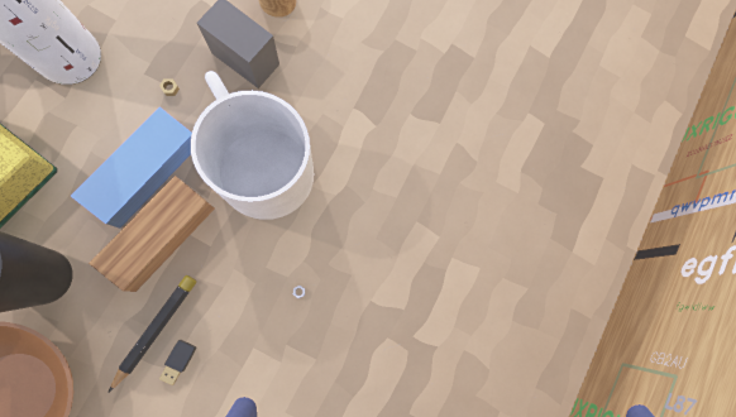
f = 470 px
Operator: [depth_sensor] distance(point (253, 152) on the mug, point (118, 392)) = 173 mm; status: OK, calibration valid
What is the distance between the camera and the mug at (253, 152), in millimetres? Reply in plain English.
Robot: It's 329 mm away.
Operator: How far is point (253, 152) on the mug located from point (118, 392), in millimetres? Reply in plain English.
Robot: It comes to 173 mm.
